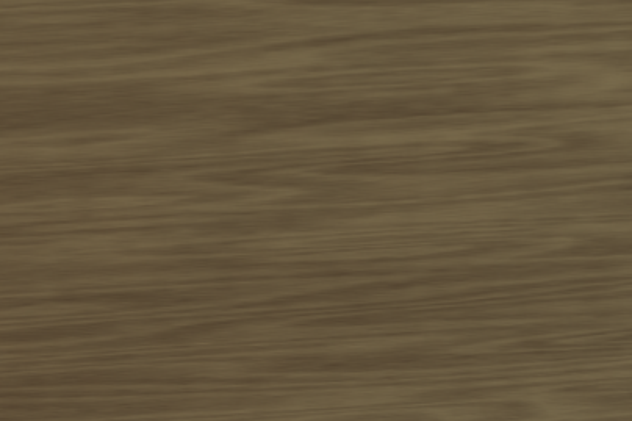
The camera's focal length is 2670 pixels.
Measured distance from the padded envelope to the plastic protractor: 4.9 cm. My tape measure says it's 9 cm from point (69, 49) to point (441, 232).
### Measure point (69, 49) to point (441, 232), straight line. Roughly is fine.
9 cm.

